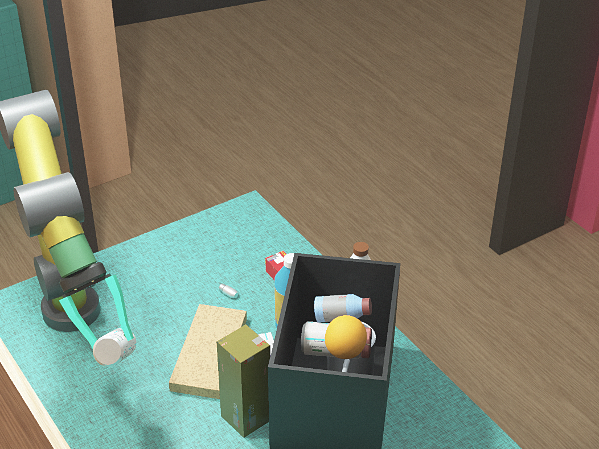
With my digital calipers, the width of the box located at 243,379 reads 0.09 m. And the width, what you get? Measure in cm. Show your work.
True span ≈ 9.0 cm, as given
Answer: 9.0 cm
